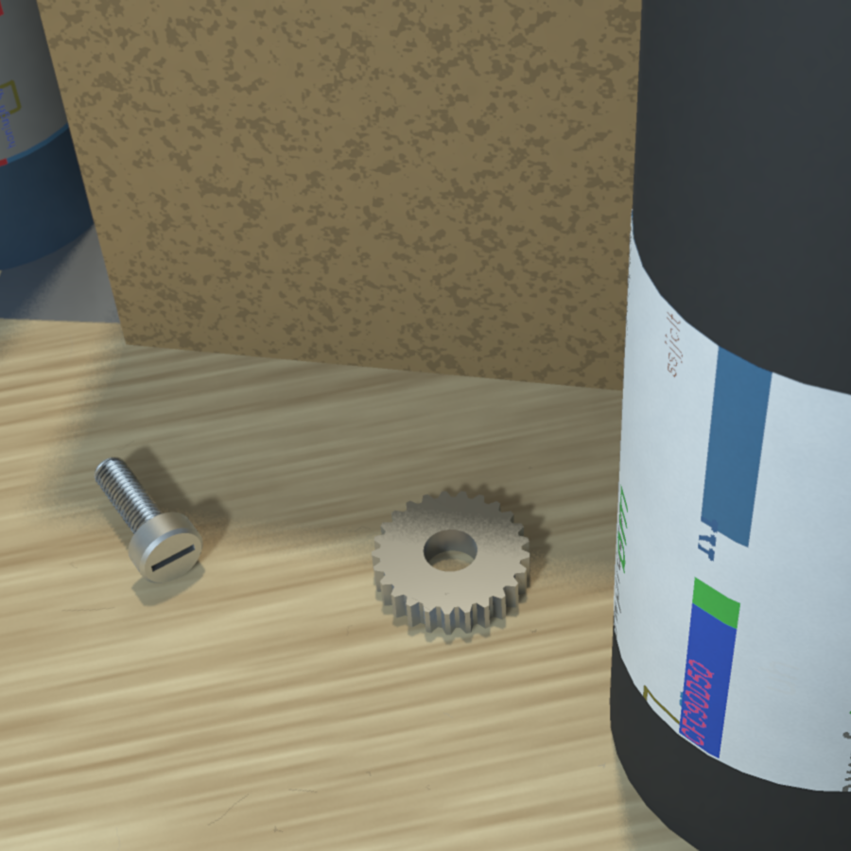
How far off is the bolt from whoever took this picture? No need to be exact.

Somewhere near 43 cm.

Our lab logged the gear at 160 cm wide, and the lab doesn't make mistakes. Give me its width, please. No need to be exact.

About 4 cm, going by the photo. Is 160 cm a typo?

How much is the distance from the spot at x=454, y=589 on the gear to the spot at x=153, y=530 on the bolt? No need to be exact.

My estimate is 8 cm.

